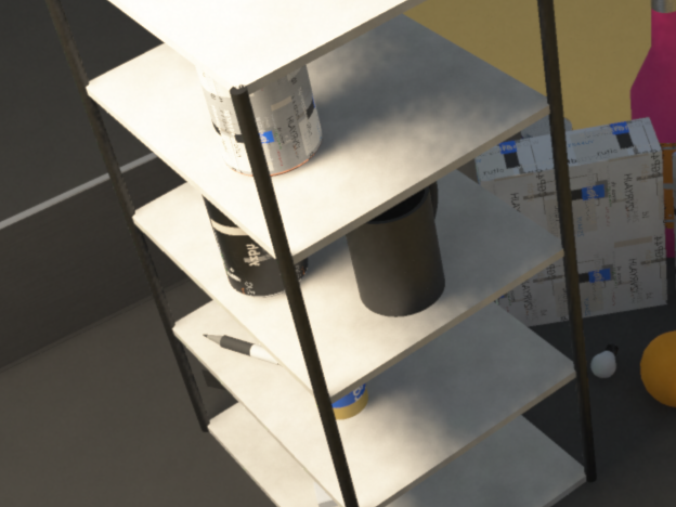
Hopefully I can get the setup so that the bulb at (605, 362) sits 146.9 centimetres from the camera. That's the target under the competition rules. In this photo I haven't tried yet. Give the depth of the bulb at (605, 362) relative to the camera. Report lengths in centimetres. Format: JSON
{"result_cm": 133}
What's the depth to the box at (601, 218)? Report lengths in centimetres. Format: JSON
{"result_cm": 132.7}
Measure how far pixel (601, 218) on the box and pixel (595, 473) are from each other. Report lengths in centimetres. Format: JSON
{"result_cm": 24.5}
